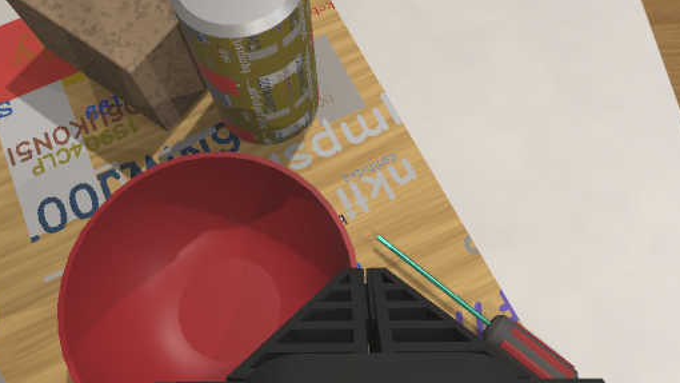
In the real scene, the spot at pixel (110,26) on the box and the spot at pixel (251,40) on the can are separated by 10.5 centimeters, point to point.
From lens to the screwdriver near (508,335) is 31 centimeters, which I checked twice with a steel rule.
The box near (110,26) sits 32 centimeters from the camera.
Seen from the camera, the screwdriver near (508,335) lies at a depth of 31 centimeters.
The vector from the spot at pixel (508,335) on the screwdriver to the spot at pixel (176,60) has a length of 23.8 centimeters.
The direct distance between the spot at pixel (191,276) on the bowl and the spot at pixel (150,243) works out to 3.1 centimeters.
